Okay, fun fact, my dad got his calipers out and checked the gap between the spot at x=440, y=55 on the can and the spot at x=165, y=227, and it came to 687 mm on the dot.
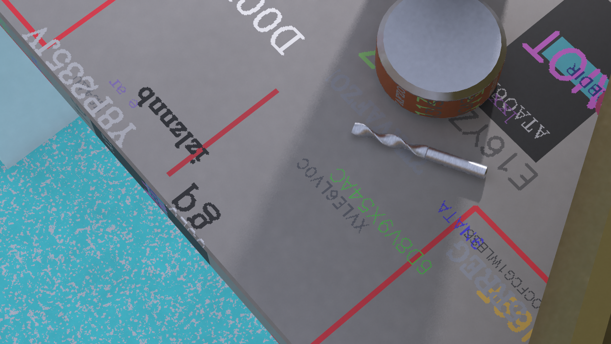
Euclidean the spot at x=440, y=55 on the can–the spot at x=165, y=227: 687 mm
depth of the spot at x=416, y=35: 622 mm
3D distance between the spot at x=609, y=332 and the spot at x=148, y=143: 249 mm
